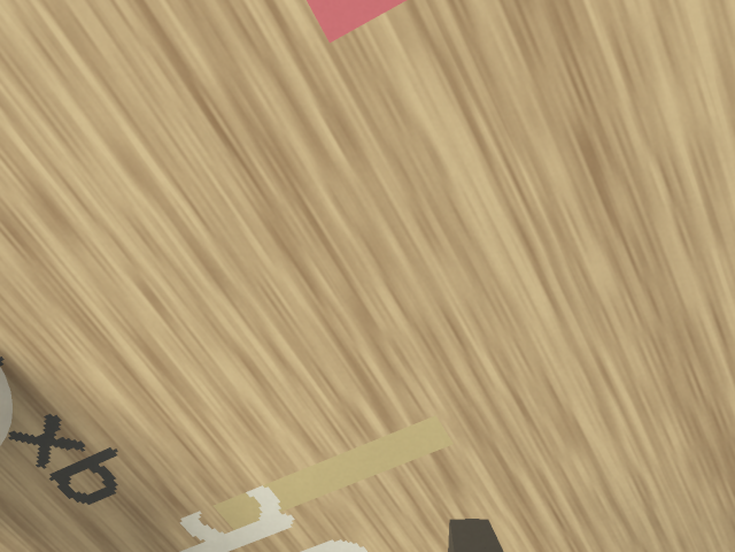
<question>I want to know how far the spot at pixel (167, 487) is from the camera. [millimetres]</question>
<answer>The depth at the spot at pixel (167, 487) is 119 mm.</answer>
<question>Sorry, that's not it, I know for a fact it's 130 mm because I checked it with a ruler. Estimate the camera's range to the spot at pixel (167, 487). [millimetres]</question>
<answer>The range from the camera to the spot at pixel (167, 487) is 130 mm.</answer>
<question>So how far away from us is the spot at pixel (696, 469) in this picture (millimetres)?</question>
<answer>Relative to the camera, the spot at pixel (696, 469) sits at a depth of 127 mm.</answer>
